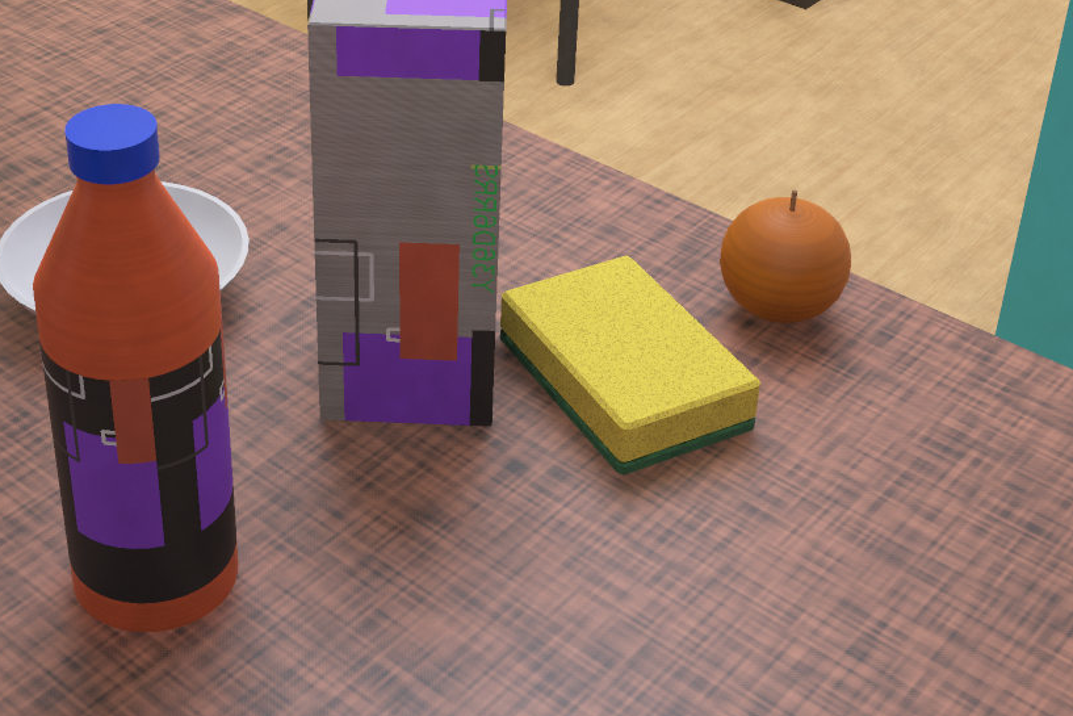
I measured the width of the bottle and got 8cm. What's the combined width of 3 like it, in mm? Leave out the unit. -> 240
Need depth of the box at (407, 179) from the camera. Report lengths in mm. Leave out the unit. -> 906
